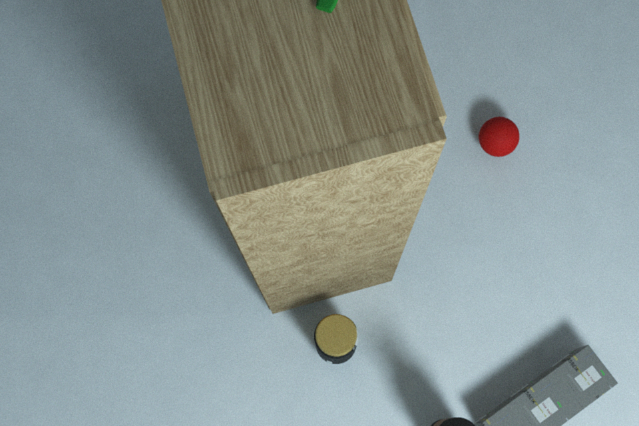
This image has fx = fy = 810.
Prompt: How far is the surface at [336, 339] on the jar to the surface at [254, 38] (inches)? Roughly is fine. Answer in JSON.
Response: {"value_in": 23}

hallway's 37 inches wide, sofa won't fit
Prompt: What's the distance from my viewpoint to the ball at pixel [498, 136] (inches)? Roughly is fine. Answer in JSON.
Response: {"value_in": 52}

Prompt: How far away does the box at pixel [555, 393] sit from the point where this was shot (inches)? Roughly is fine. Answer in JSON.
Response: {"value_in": 47}

